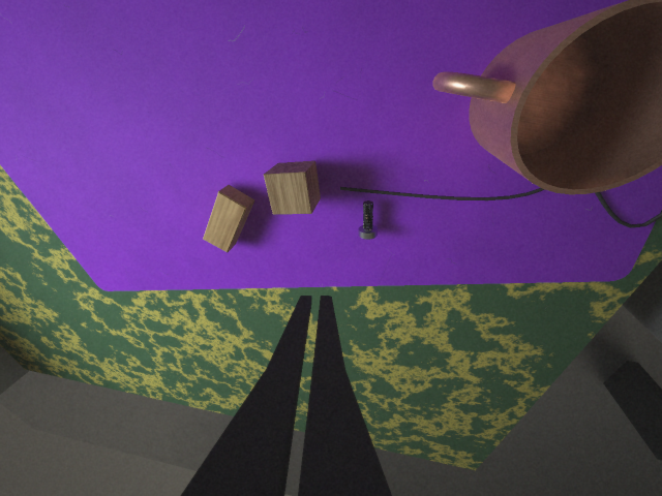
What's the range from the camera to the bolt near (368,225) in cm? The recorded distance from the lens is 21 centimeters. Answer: 21 centimeters
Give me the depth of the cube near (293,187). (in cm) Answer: 18 centimeters
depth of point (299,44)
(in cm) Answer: 16 centimeters
